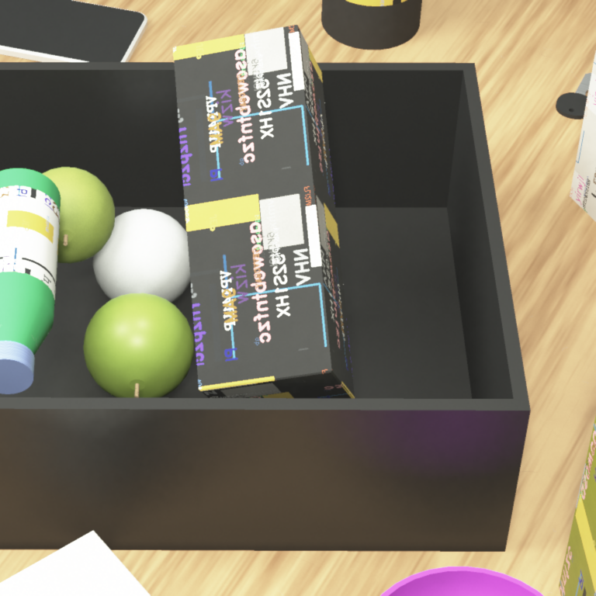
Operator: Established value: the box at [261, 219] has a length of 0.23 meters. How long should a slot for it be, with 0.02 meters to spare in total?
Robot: That would be 0.25 meters.
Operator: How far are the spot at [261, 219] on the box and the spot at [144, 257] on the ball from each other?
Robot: Straight line: 0.17 meters.
